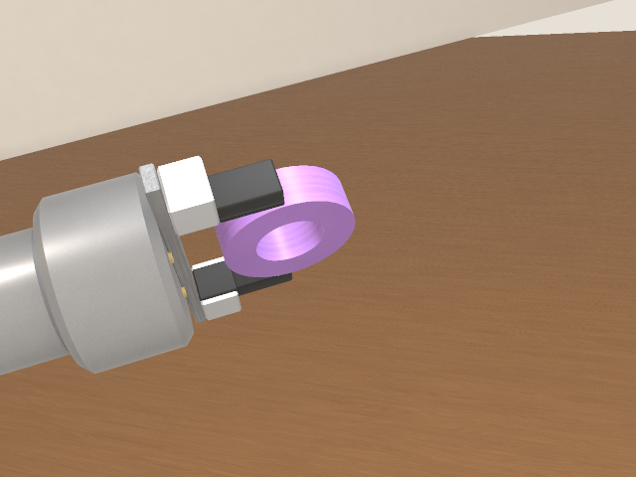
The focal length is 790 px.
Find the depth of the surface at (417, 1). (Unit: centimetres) Roughly 417.3 cm from the viewpoint.
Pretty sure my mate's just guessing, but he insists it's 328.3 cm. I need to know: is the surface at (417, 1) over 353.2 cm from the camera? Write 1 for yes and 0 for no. 1
